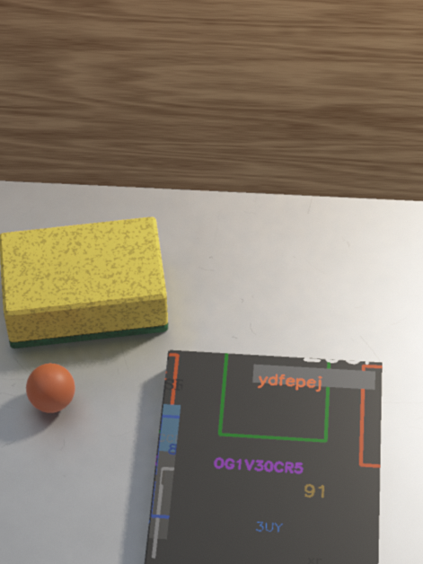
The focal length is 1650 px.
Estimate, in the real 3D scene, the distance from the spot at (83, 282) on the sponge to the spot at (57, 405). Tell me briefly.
The distance is about 7.5 cm.

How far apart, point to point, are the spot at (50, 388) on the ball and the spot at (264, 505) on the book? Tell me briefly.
About 13.8 cm.

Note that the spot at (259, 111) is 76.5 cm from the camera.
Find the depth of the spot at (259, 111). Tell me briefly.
It's 76.5 cm.

